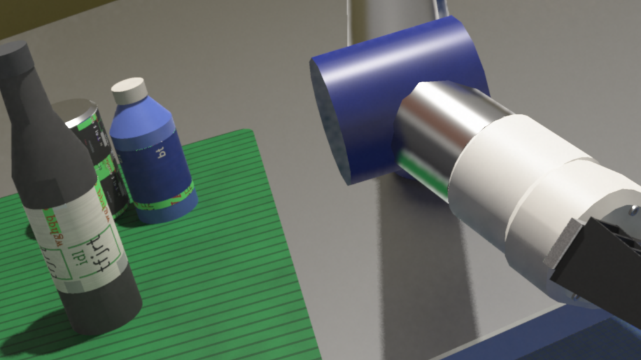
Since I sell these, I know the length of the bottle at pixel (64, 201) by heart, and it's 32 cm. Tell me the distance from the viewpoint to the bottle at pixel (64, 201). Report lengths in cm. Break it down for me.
Real size = 32.0 cm (from the question)
Opposite edges: (2, 44), (115, 329)
Size in pixels = sqrt((115 - 2)**2 + (329 - 44)**2) = 307 px
Focal length ~ 1050 px
Depth = focal length * real size / size in pixels = 1050 * 32.0 / 307 = 109.4 cm
